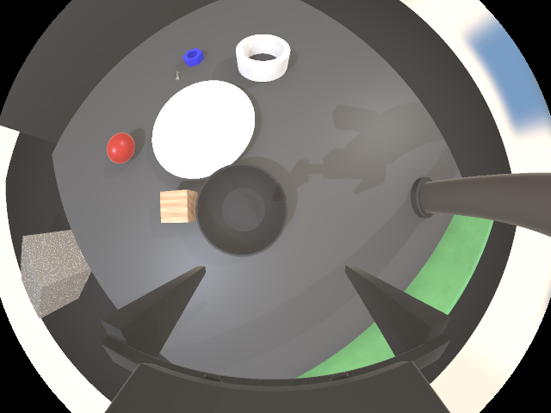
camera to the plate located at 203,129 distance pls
The plate located at 203,129 sits about 27.3 centimeters away.
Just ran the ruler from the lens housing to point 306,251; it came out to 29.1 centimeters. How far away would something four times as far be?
It works out to 116.4 centimeters.
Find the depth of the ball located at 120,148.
21.8 centimeters.
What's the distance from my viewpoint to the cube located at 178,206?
23 centimeters from the camera.
